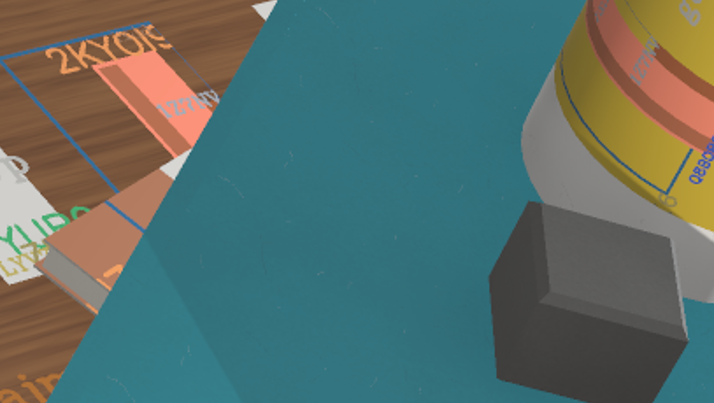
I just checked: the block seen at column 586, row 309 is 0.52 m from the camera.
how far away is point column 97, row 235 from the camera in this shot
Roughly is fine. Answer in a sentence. That's 1.02 m.
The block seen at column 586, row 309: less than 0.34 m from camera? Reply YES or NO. NO
